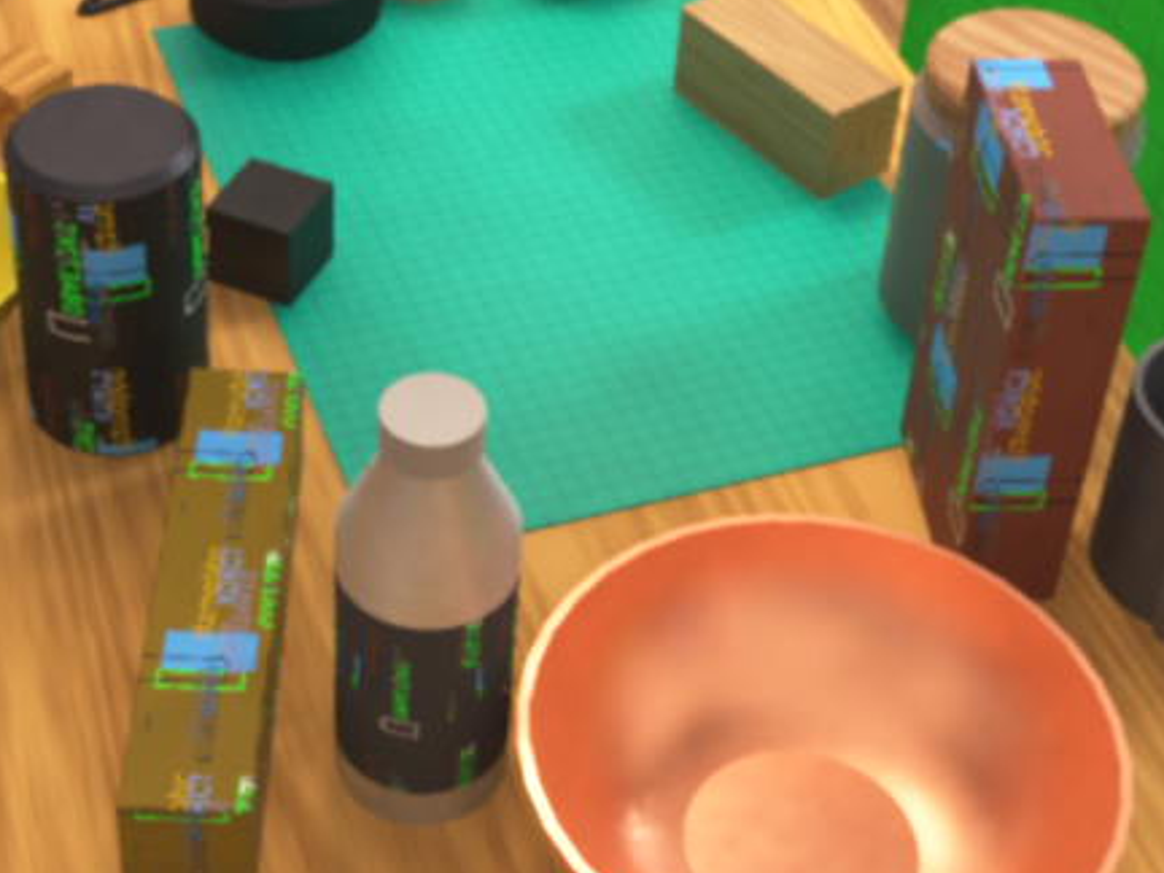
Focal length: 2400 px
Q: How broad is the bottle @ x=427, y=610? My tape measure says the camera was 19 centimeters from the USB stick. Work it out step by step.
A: Distance ≈ 69.1 cm
Edges: (335, 598), (515, 598)
Size in pixels = 515 - 335 = 180 px
Physical size = distance * size in pixels / focal length = 69.1 * 180 / 2400 = 5.2 cm
